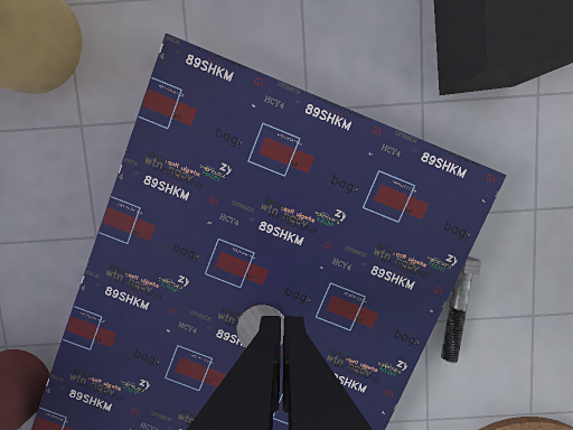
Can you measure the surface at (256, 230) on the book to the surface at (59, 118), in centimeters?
11.2 centimeters.
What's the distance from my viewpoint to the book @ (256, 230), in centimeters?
14.1 centimeters.
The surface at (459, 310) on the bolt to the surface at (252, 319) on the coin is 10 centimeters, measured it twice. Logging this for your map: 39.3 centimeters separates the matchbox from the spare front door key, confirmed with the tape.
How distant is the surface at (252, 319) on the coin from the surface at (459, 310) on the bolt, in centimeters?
10 centimeters.
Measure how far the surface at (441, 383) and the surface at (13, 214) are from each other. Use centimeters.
23.6 centimeters.
